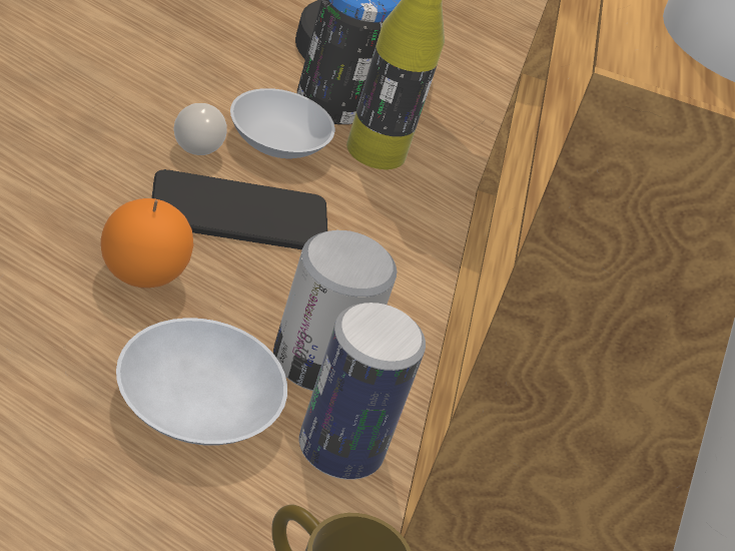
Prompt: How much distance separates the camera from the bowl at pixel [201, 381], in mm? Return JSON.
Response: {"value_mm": 1067}

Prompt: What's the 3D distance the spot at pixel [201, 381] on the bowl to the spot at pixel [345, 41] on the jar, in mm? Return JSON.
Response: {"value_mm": 401}

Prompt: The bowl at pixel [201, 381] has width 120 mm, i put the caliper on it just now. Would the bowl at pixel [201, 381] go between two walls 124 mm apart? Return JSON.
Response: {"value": true}

